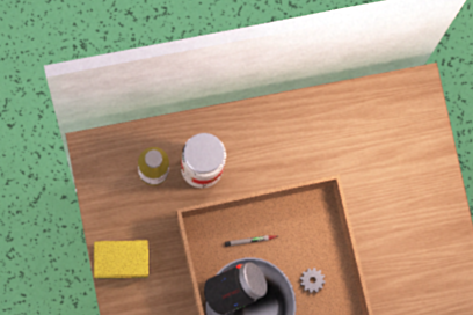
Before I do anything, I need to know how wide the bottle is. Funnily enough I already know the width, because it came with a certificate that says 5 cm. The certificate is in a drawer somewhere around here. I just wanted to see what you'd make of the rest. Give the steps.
Actual size = 5.0 cm, as given
So the width is 5.0 cm.
